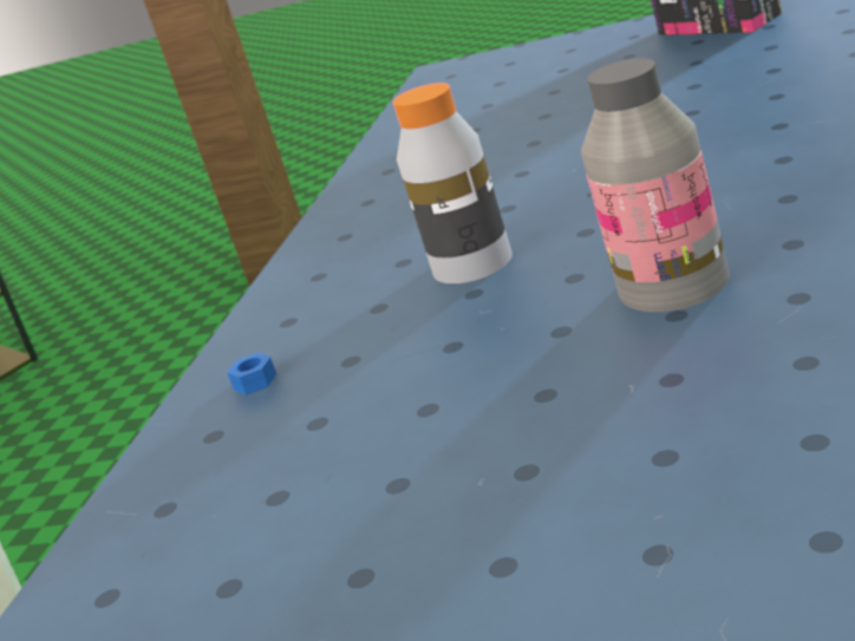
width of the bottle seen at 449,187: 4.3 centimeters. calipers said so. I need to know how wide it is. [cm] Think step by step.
True span ≈ 4.3 cm (your figure)
There's nothing to calculate: the width is 4.3 cm.
